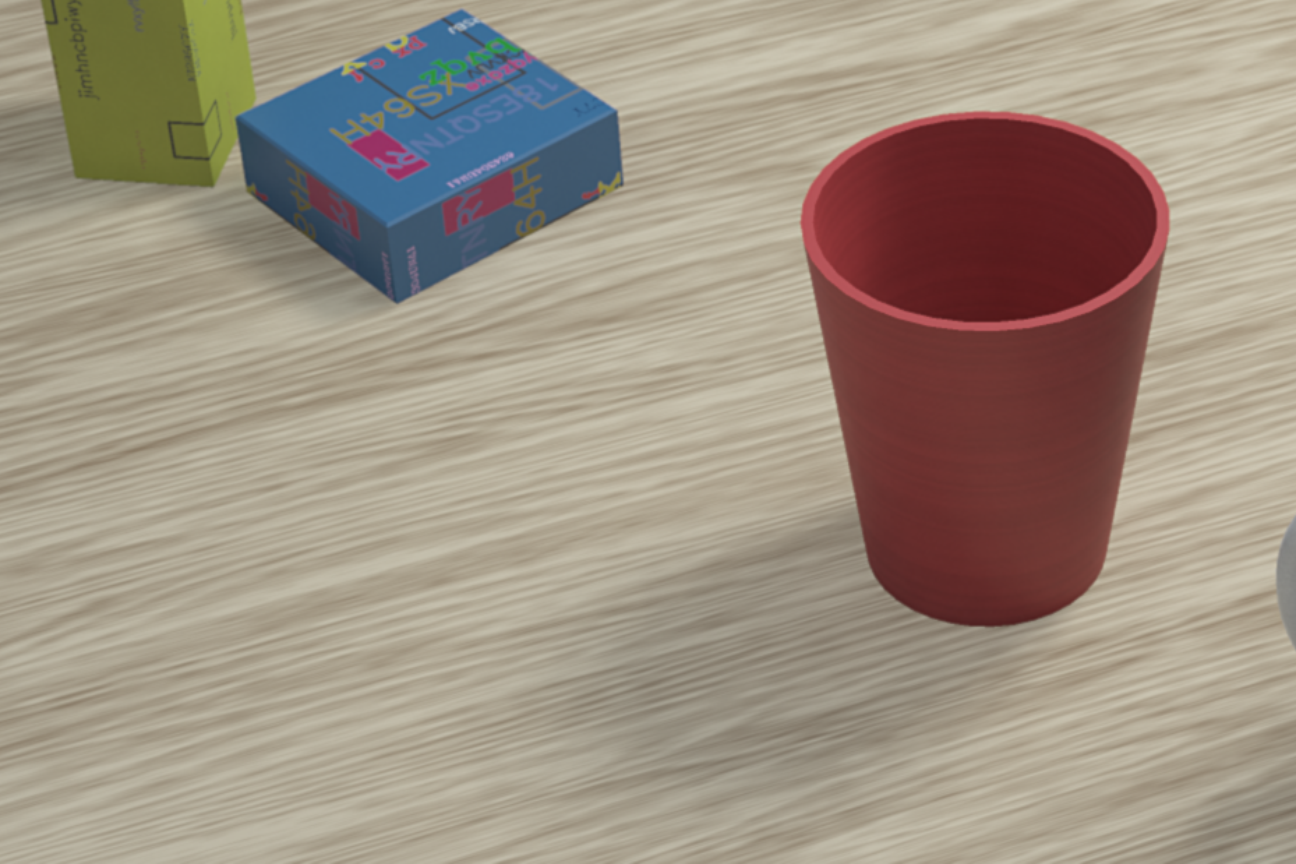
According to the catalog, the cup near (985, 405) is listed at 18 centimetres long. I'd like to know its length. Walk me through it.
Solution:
Actual size: about 18.0 cm (given)
No estimate is needed, so the answer is 18.0 cm.
